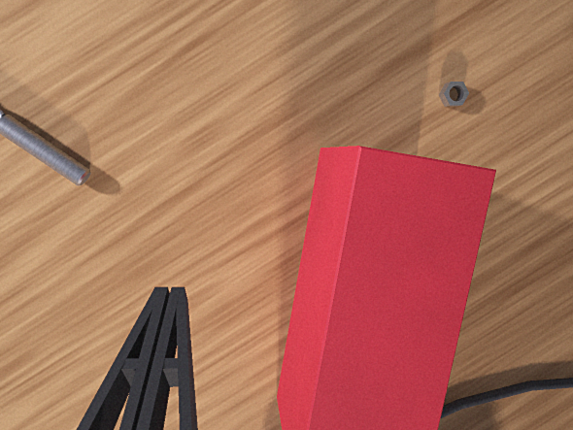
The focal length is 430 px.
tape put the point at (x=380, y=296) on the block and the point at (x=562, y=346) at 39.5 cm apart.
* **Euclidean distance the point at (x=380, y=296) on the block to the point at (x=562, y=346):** 39.5 cm
